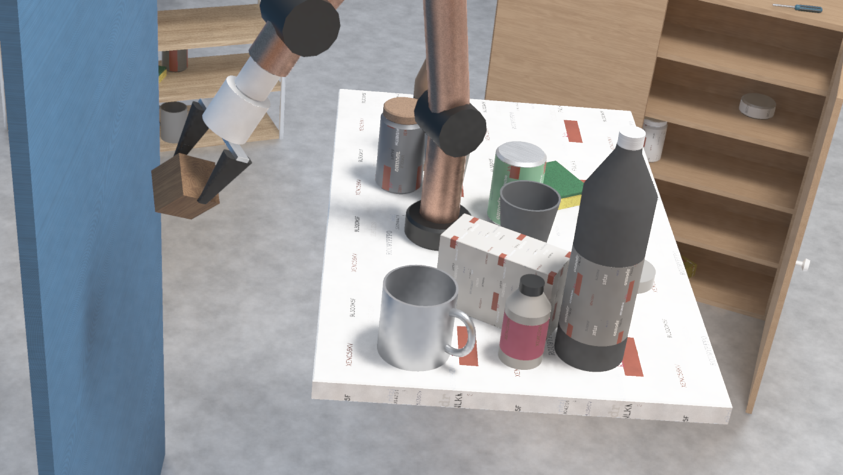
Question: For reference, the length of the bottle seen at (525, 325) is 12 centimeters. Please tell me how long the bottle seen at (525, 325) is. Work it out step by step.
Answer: Real size = 12.0 cm, as given
No estimate is needed, so the answer is 12.0 cm.
